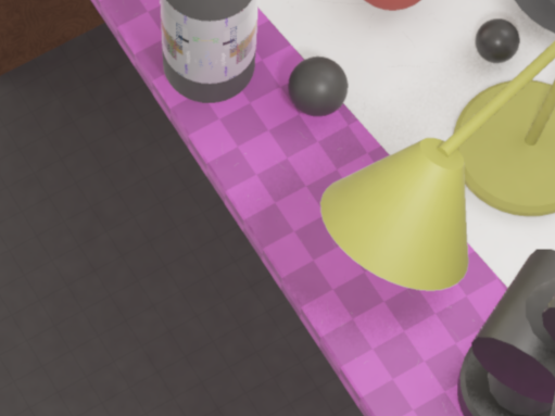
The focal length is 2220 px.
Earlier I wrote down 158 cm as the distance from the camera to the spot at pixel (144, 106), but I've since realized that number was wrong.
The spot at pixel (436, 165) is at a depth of 180 cm.
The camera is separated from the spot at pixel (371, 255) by 181 cm.
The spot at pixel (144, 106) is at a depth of 283 cm.
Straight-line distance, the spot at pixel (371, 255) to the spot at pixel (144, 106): 106 cm.
